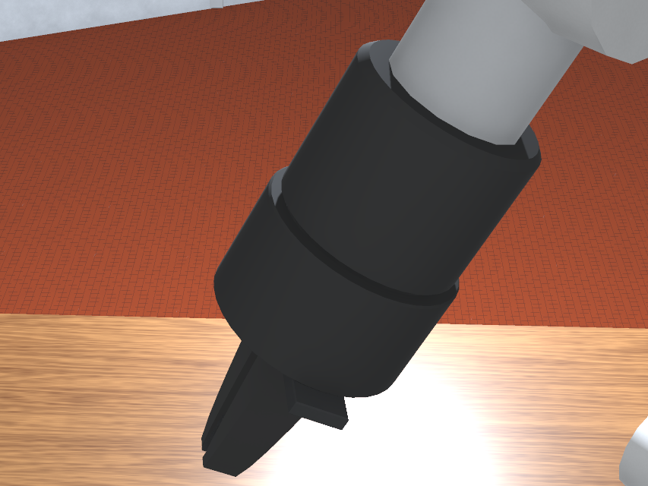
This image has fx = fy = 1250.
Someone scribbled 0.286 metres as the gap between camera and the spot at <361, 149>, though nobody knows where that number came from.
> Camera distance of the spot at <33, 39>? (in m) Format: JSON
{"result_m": 3.69}
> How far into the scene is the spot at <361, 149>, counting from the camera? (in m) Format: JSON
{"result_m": 0.412}
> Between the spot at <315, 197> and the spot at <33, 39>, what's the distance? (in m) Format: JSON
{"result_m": 3.425}
